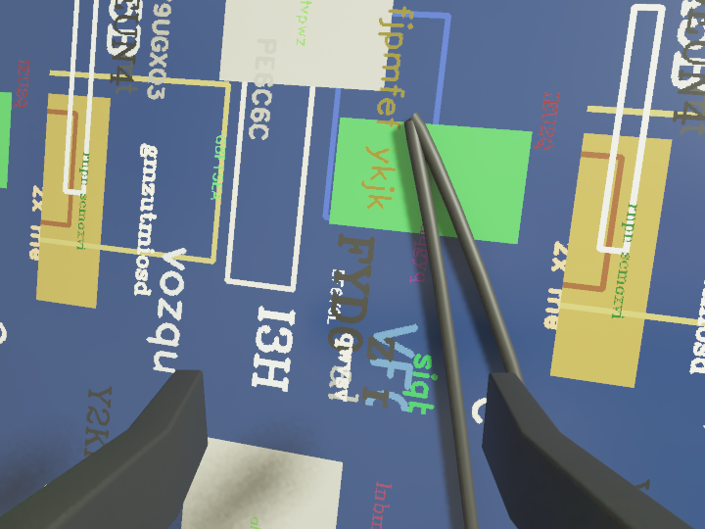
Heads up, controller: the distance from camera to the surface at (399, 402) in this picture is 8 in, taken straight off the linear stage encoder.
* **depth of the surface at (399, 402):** 8 in
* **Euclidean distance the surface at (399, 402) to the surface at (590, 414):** 2.7 in
